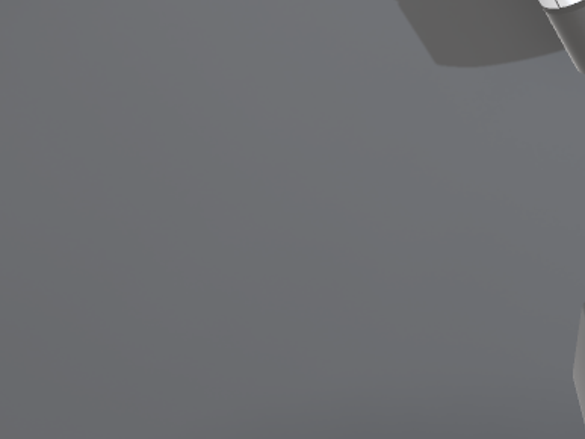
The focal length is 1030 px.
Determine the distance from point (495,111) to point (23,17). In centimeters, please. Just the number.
6.9
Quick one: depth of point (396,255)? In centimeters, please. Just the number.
16.6
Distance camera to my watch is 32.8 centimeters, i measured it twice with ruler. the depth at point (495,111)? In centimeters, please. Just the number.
15.1
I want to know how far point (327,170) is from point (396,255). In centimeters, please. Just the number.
2
